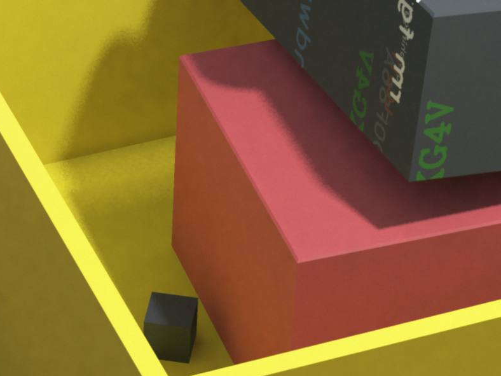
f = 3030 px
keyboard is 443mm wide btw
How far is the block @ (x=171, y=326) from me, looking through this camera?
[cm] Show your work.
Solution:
True size ≈ 1.8 cm
Edge pixels: (144, 324), (195, 331)
Apparent size = √((195 - 144)² + (331 - 324)²) = 51 px
Distance from the camera = focal length · true size / apparent size = 3030 · 1.8 / 51 = 106.9 cm
